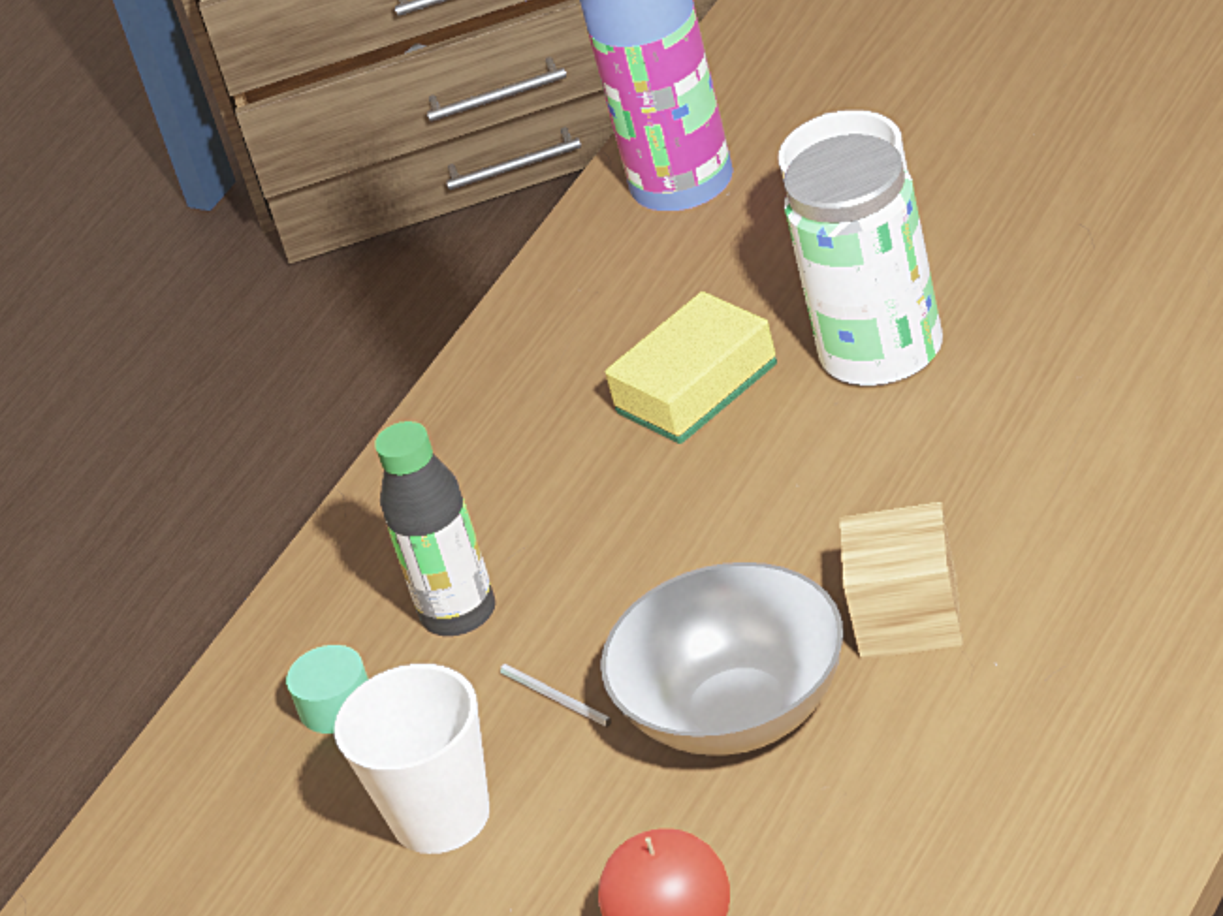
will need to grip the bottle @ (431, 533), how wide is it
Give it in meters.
0.04

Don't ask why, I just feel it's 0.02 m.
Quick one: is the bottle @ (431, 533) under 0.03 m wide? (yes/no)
No

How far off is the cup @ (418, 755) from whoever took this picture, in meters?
1.98

